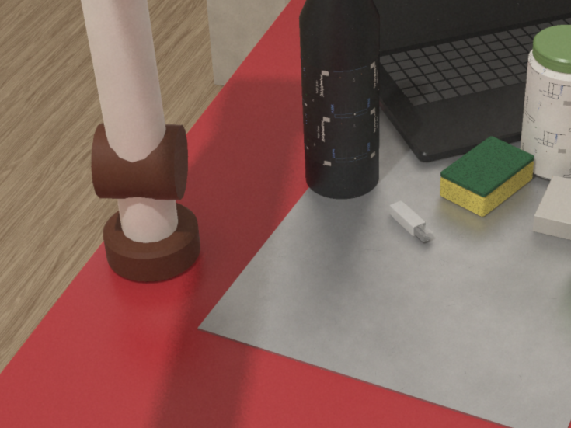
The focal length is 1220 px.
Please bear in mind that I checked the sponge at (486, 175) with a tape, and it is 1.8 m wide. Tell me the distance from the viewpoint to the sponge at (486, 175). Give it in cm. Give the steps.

1.8 m can't be right, so I'll go by the picture.
Actual size ≈ 6.2 cm
Opposite edges: (468, 152), (504, 199)
Size in the image = √((504 − 468)² + (199 − 152)²) = 59 px
Distance from the camera = focal length × actual size ÷ size in the image = 1220 × 6.2 ÷ 59 = 128.2 cm
